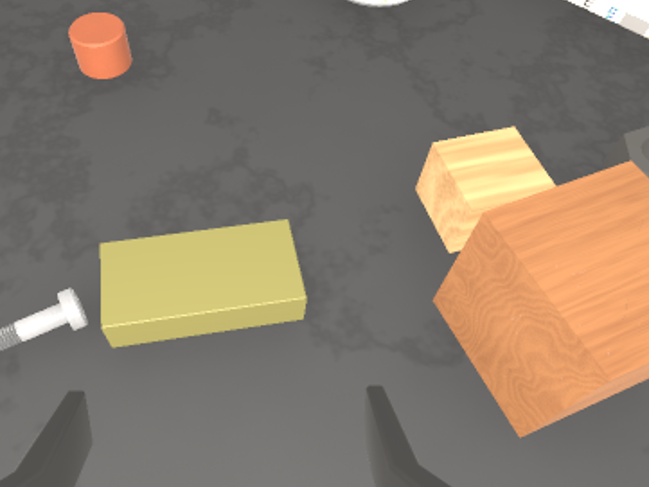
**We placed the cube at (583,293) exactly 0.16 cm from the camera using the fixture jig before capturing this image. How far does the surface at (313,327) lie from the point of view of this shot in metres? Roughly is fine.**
Roughly 0.21 m.

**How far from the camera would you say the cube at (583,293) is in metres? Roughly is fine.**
That 0.16 cm doesn't fit this picture. I'd estimate 0.16 m.

